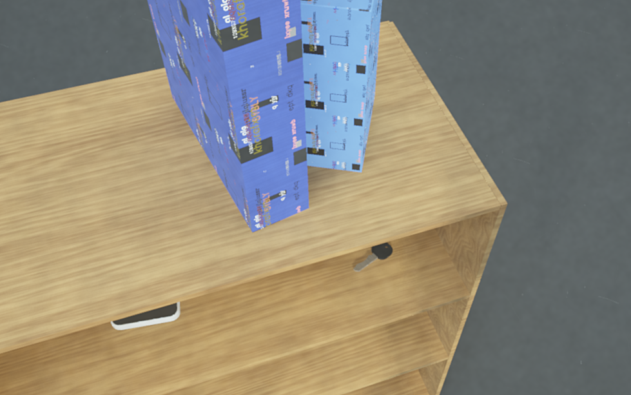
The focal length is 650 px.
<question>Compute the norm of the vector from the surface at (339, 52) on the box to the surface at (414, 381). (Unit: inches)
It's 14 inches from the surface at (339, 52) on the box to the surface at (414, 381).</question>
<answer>14 inches</answer>
